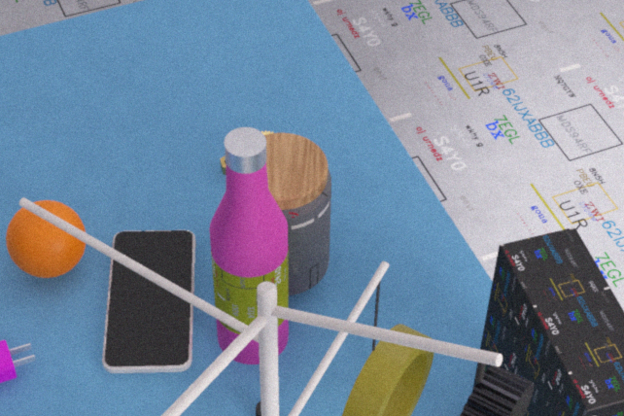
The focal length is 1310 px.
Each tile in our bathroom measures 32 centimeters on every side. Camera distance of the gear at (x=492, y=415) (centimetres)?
62.2
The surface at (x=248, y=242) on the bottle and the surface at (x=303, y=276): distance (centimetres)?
14.7
